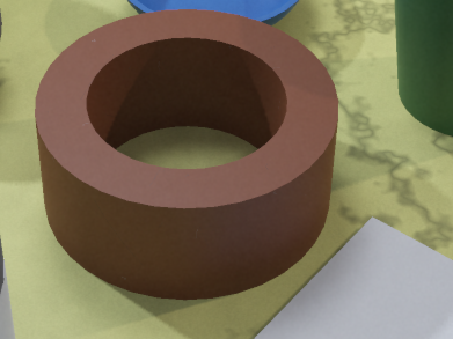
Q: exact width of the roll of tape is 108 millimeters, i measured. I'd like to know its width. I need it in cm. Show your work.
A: True span ≈ 10.8 cm (your figure)
So the width is 10.8 cm.
